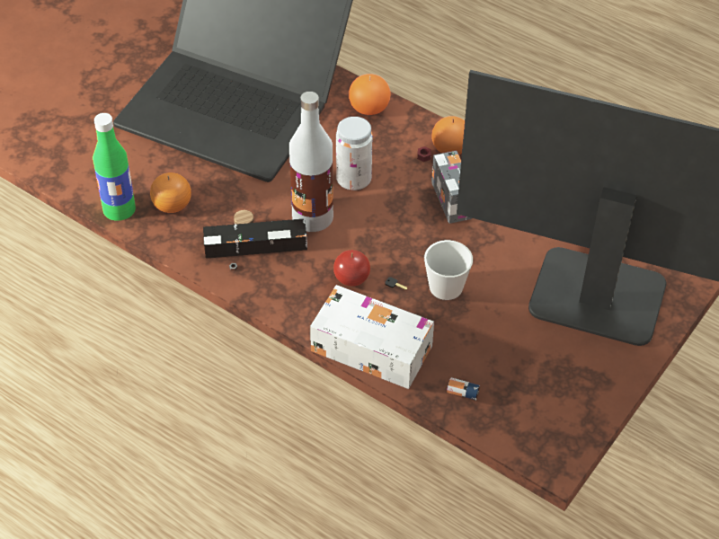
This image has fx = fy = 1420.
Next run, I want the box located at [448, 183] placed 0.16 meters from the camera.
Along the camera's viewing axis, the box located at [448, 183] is 2.59 meters out.
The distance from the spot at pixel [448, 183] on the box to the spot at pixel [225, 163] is 0.44 meters.
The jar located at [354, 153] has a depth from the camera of 2.59 meters.
